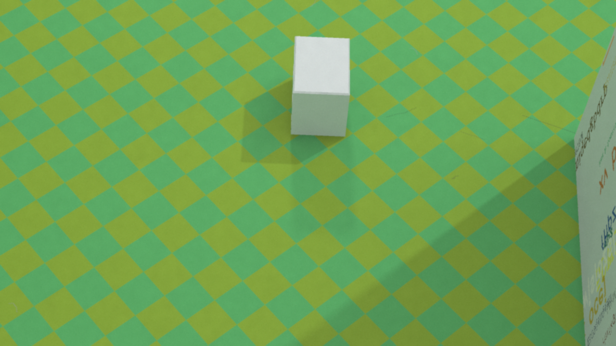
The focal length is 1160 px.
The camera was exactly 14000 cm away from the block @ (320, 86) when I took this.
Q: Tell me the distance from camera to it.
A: That 14000 cm doesn't fit this picture. I'd estimate 67.3 cm.
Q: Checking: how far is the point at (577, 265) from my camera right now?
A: Approx. 65.6 cm
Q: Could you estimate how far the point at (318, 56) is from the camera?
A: Approx. 68.6 cm
